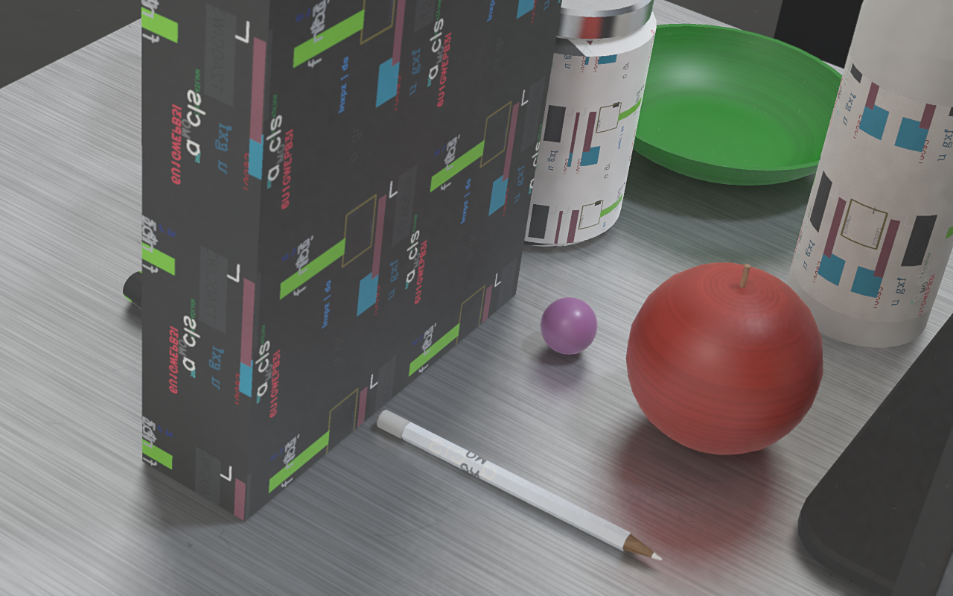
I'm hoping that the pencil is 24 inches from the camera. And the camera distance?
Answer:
27.6 inches.
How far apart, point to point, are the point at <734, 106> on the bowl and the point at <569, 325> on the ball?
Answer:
10.3 inches.
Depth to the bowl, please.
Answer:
38.3 inches.
